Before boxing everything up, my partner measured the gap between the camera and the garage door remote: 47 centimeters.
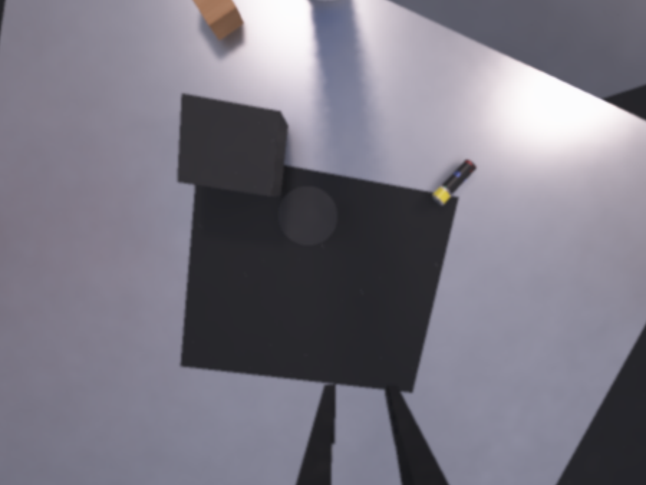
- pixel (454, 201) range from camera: 48 centimeters
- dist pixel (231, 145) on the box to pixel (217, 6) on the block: 17 centimeters
